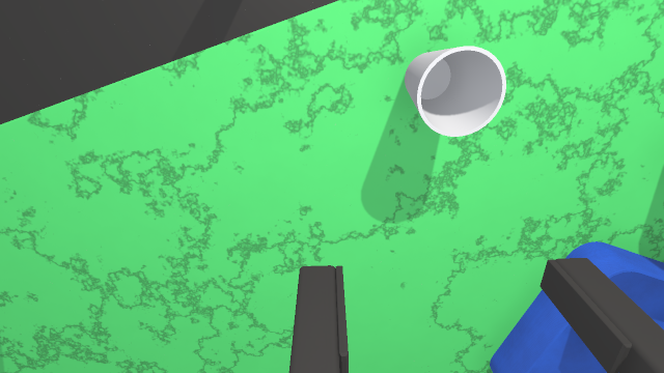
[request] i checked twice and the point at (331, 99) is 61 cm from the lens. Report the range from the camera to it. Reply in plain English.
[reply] It's 61 cm away.
